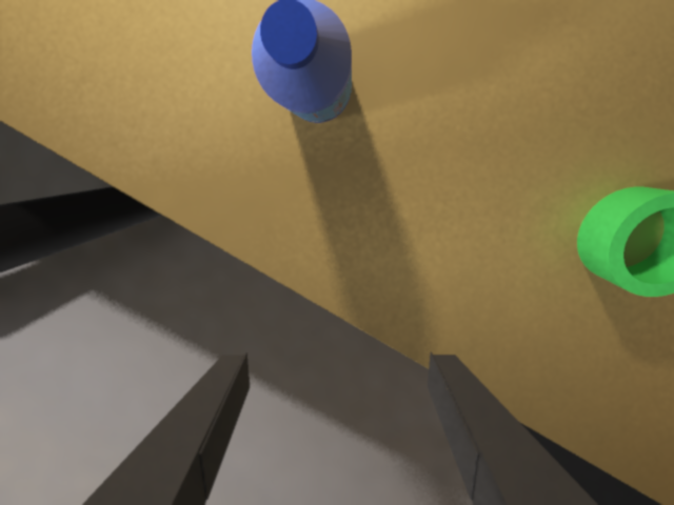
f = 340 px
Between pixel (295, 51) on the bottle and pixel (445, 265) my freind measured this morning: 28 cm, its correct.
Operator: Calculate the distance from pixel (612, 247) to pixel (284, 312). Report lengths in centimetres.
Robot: Around 78.7 cm
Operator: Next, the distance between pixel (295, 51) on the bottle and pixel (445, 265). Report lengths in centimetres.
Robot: 28 cm
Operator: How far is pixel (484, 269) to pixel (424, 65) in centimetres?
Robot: Around 22.4 cm
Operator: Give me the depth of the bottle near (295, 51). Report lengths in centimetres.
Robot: Around 18.1 cm
